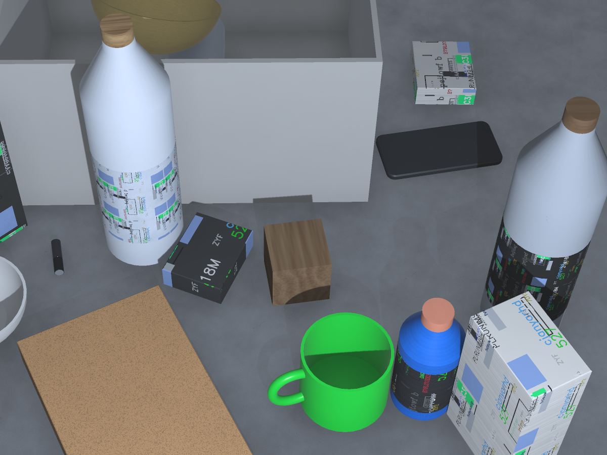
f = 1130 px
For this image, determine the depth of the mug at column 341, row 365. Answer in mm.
about 1171mm
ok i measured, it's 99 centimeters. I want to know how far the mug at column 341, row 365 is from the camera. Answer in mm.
990mm
